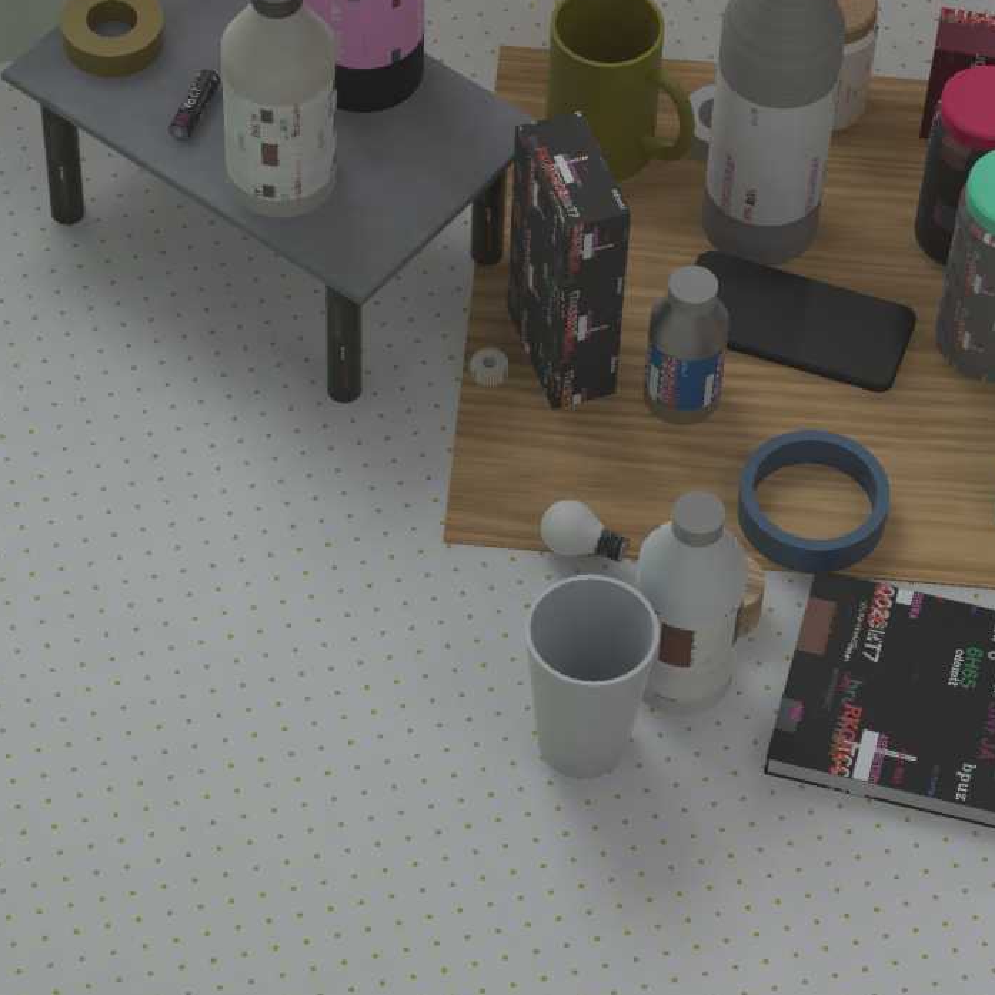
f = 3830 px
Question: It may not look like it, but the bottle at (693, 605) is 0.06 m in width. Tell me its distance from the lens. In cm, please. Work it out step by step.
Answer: True size = 6.0 cm (from the question)
Opposite edges: (647, 598), (742, 609)
Apparent size = √((742 − 647)² + (609 − 598)²) = 96 px
Depth = focal length × true size ÷ apparent size = 3830 × 6.0 ÷ 96 = 239.4 cm
